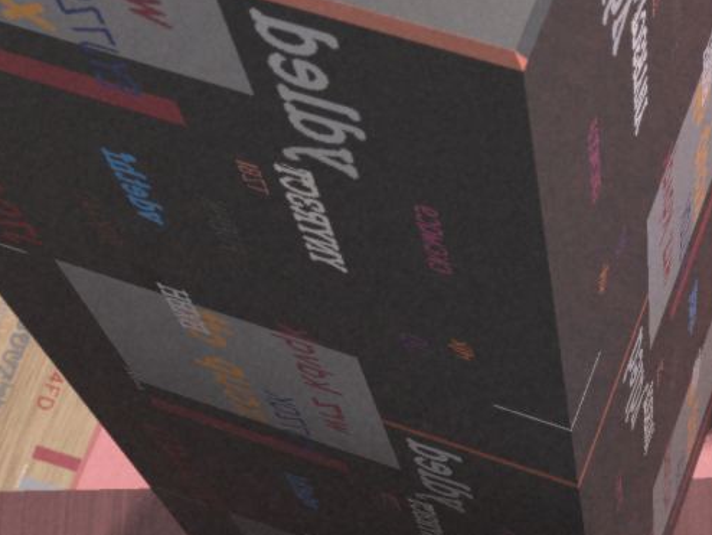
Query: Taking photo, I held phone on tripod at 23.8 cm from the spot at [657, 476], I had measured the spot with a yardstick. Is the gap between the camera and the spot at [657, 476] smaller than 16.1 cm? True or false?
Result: False.
